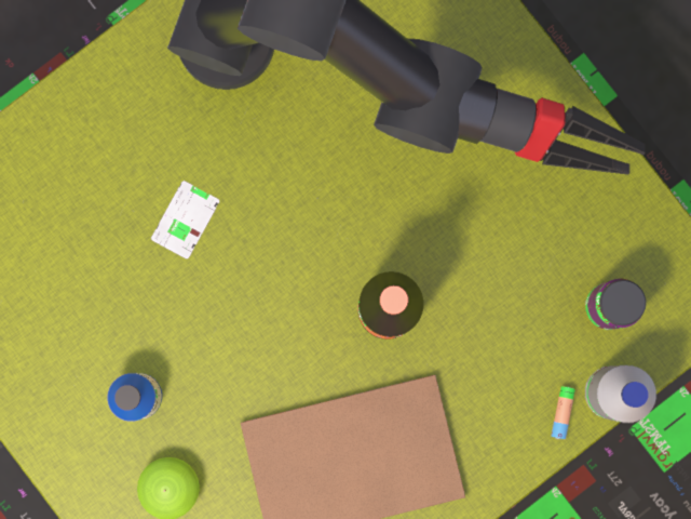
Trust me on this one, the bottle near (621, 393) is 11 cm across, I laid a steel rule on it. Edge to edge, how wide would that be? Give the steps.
Physical size = 11.0 cm, as given
Answer: 11.0 cm
